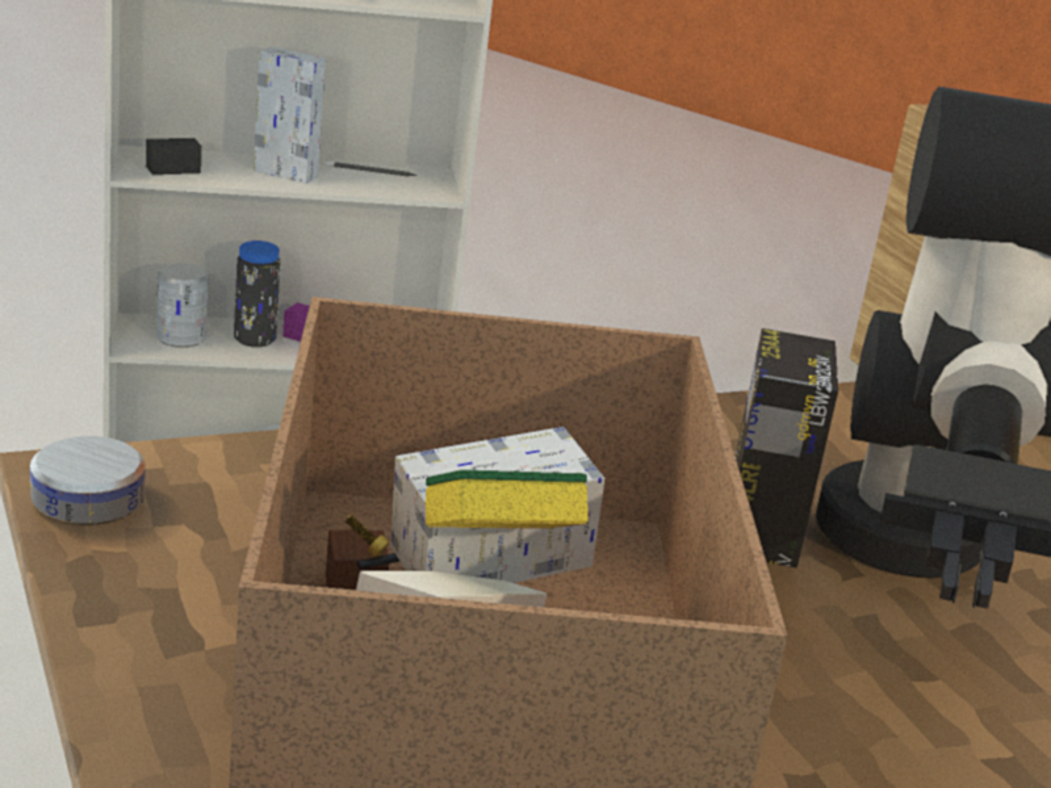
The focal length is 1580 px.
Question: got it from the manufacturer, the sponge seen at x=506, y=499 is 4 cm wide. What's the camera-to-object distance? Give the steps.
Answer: Actual span ≈ 4.0 cm (your figure)
Endpoints: (506, 470), (506, 526)
Span in the image = 526 - 470 = 56 px
Distance from the camera = focal length · actual span / span in the image = 1580 · 4.0 / 56 = 112.9 cm
